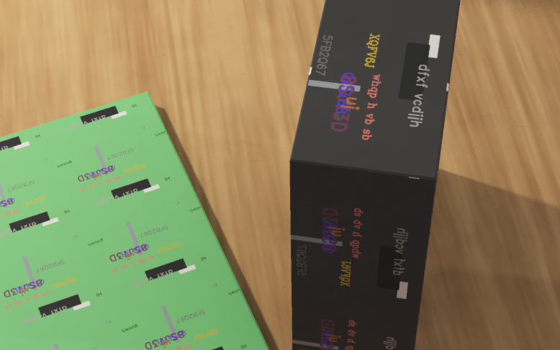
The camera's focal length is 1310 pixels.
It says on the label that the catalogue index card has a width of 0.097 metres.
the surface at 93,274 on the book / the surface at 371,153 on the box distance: 0.237 metres
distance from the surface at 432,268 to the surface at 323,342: 0.102 metres
